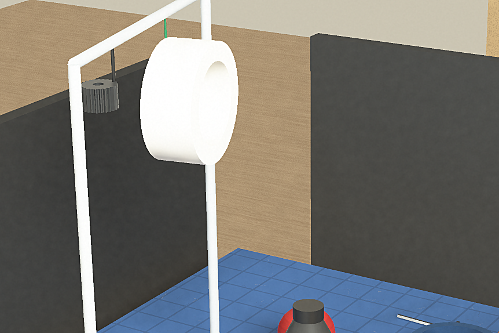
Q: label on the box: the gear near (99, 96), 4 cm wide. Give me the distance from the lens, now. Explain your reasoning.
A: True span = 4.0 cm (from the question)
Edge pixels: (82, 96), (117, 94)
Apparent span = sqrt((117 - 82)^2 + (96 - 94)^2) = 35 px
Focal length ≈ 1480 px
Depth = focal length * true span / apparent span = 1480 * 4.0 / 35 = 169.1 cm
